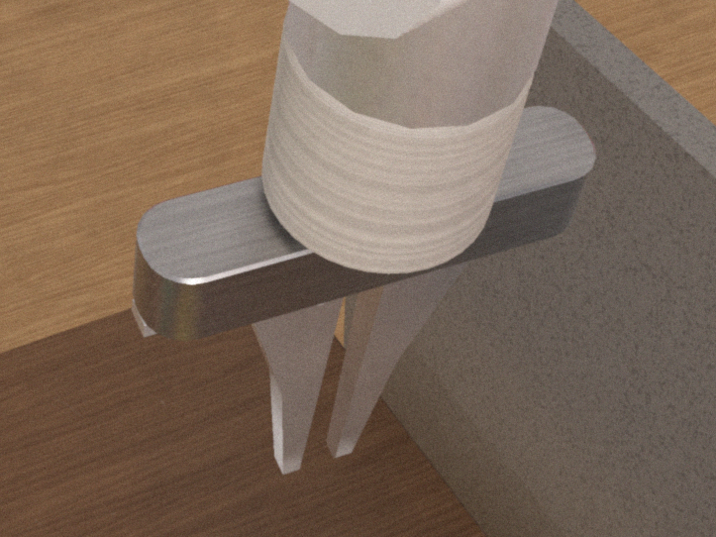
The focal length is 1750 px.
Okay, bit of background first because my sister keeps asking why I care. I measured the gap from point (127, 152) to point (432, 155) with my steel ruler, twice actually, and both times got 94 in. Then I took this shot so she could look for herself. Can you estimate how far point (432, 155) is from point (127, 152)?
In the real scene, point (127, 152) and point (432, 155) are separated by 94 in, point to point.

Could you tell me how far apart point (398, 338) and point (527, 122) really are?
Point (398, 338) and point (527, 122) are 3.4 in apart.

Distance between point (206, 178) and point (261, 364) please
As the crow flies, point (206, 178) to point (261, 364) is 67.8 in.

